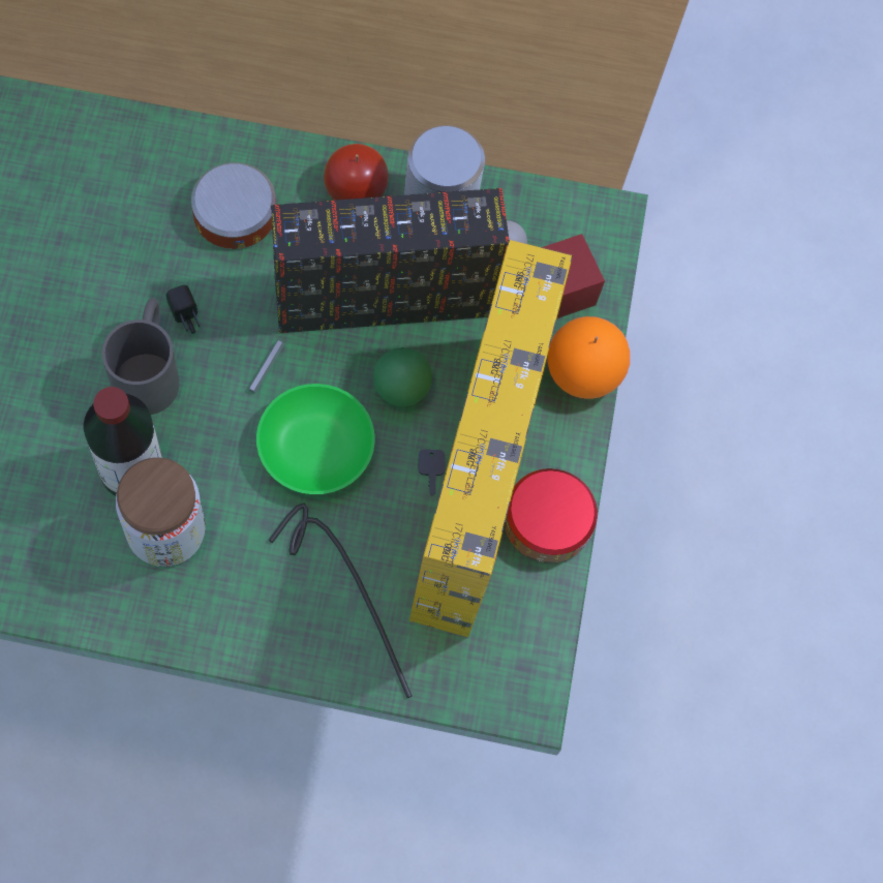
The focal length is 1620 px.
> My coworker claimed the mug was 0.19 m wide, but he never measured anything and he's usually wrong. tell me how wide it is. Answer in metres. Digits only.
0.07
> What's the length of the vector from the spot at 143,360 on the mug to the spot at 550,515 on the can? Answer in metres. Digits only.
0.43
